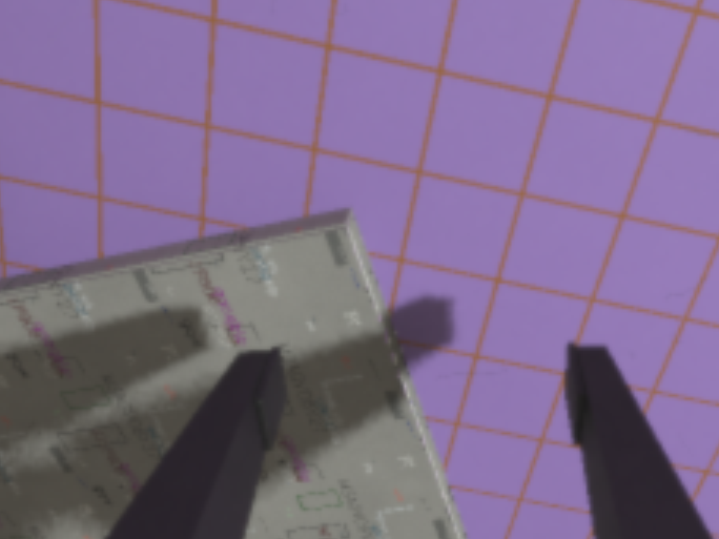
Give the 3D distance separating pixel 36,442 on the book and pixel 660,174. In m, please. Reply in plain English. approx 0.194 m
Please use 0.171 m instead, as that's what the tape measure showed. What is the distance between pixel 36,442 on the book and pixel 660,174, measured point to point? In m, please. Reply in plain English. Straight line: 0.171 m.
